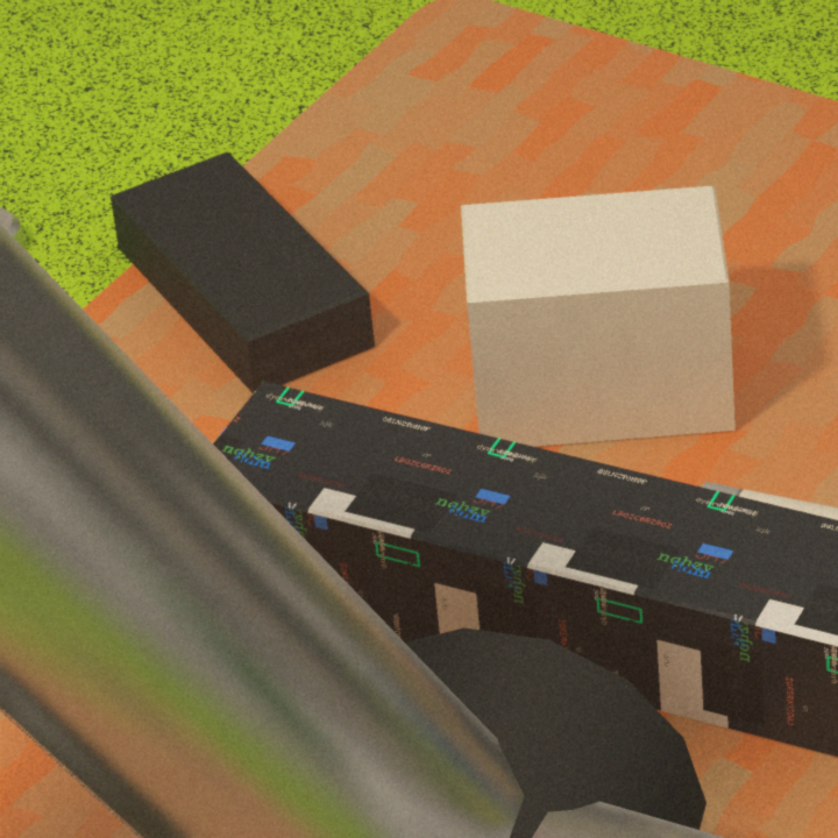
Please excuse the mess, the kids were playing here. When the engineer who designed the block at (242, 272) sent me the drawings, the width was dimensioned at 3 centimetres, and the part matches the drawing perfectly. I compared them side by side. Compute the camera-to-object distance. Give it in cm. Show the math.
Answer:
Actual size ≈ 3.0 cm, as given
Edges: (187, 321), (296, 221)
Size in pixels = √((296 − 187)² + (321 − 221)²) = 148 px
Focal length ≈ 4070 px
Depth = focal length × actual size / size in pixels = 4070 × 3.0 / 148 = 82.5 cm
